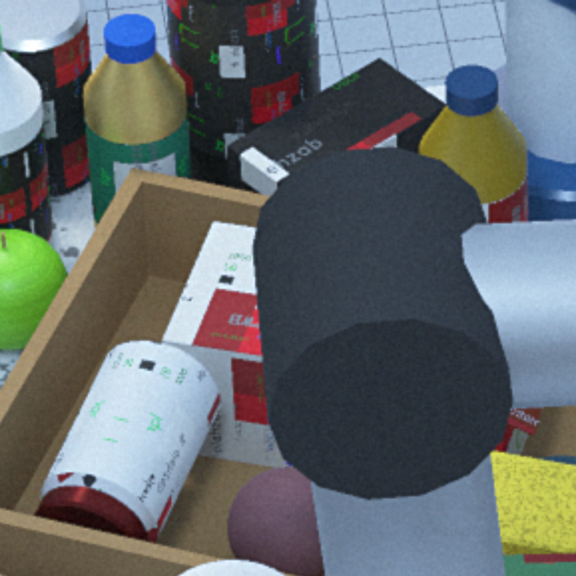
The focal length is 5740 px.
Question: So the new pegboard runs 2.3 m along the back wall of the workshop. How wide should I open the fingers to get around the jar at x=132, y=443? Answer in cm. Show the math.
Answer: Distance ≈ 315.3 cm
Edges: (76, 417), (187, 471)
Apparent span = √((187 - 76)² + (471 - 417)²) = 123 px
True span = distance · apparent span / focal length = 315.3 · 123 / 5740 = 6.8 cm
